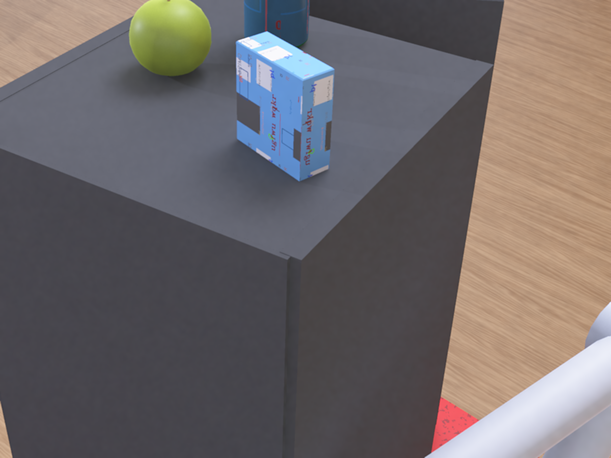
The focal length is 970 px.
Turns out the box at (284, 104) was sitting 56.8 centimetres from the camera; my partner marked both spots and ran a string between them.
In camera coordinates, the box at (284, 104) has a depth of 56.8 centimetres.
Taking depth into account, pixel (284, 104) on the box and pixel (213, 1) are 26.6 centimetres apart.
